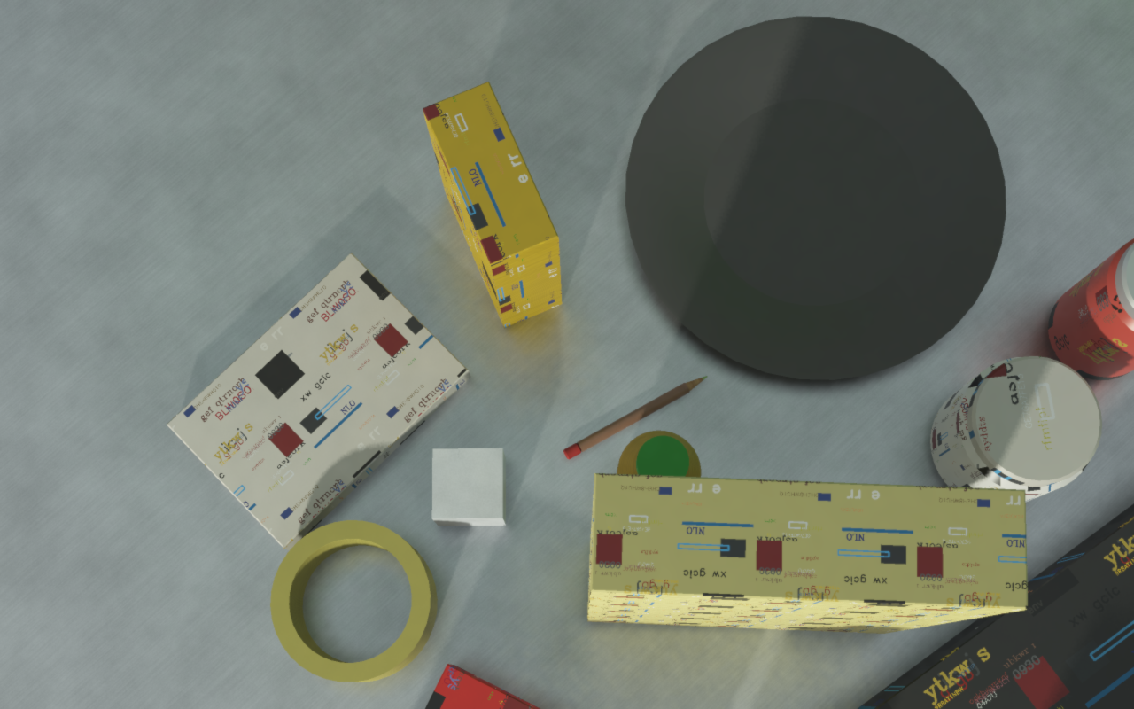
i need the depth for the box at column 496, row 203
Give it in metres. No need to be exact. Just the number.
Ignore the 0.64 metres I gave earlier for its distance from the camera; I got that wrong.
0.89
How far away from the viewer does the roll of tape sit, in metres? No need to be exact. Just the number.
0.98
